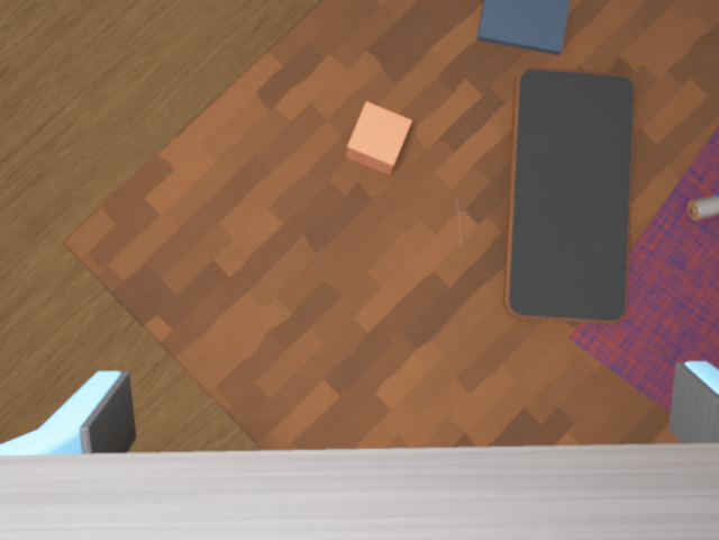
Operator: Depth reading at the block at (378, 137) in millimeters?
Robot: 422 millimeters, roughly.
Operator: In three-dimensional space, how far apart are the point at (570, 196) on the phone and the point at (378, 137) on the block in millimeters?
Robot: About 128 millimeters apart.
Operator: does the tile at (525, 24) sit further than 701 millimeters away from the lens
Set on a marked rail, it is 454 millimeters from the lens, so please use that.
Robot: No.
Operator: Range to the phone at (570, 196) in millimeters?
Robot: 445 millimeters from the camera.
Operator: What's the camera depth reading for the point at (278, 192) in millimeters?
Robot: Depth: 448 millimeters.
